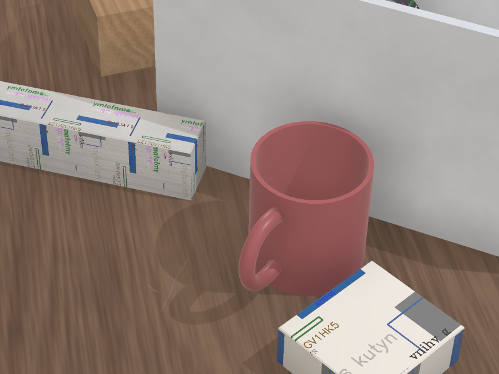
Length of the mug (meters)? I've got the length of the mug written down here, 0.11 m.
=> 0.11 m.
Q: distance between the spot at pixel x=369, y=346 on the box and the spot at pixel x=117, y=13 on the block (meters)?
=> About 0.338 m.
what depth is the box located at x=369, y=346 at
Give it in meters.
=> About 0.784 m.
